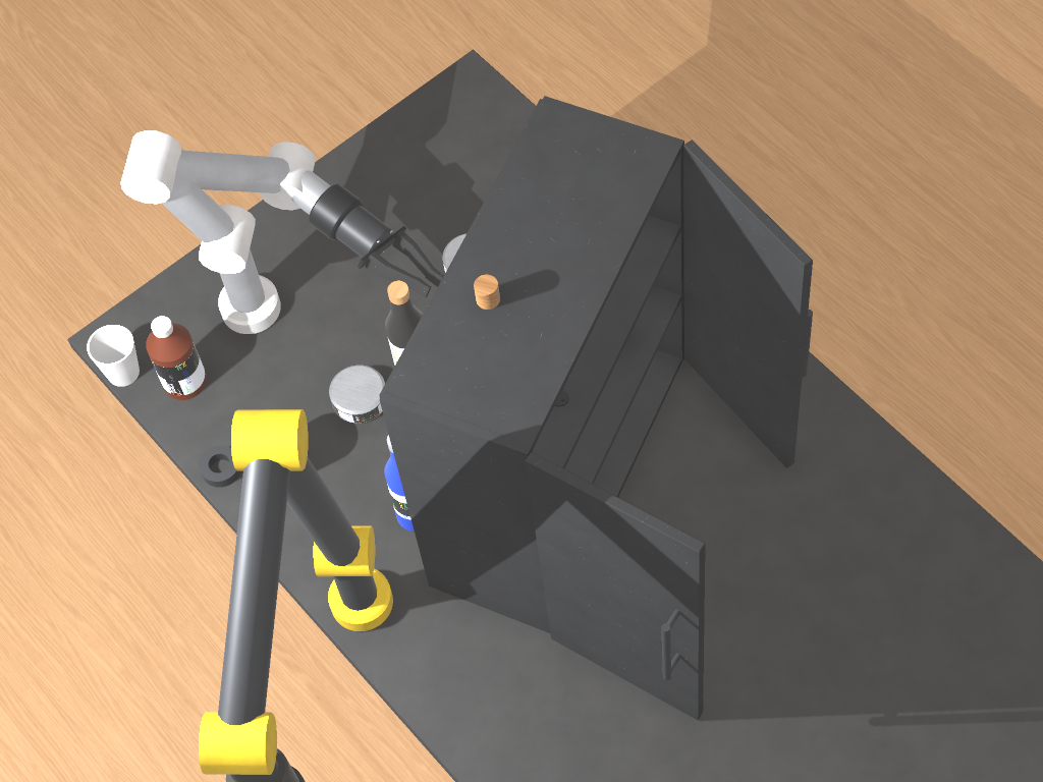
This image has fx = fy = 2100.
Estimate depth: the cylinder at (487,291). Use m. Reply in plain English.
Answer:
About 2.56 meters.
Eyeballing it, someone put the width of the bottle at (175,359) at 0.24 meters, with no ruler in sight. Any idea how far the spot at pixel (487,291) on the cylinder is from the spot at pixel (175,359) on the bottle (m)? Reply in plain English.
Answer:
Straight line: 0.71 meters.
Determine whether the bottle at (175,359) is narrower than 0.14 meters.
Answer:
yes
